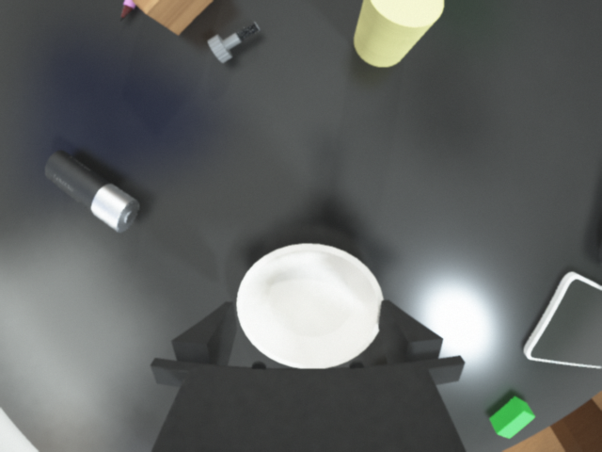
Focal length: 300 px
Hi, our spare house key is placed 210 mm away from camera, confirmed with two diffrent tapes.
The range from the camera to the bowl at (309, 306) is 161 mm.
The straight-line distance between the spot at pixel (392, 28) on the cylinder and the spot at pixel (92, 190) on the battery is 164 mm.
